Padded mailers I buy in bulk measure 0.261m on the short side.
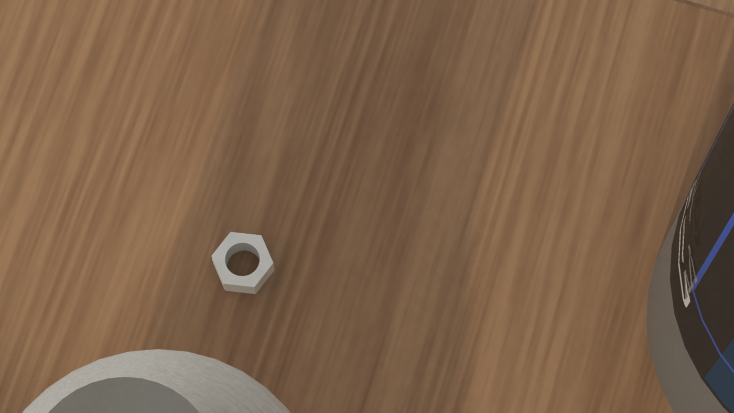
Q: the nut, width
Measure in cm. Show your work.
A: Depth ≈ 48.5 cm
Edge pixels: (217, 273), (268, 252)
Apparent span = sqrt((268 - 217)^2 + (273 - 252)^2) = 55 px
Focal length ≈ 2050 px
Physical span = depth * apparent span / focal length = 48.5 * 55 / 2050 = 1.3 cm
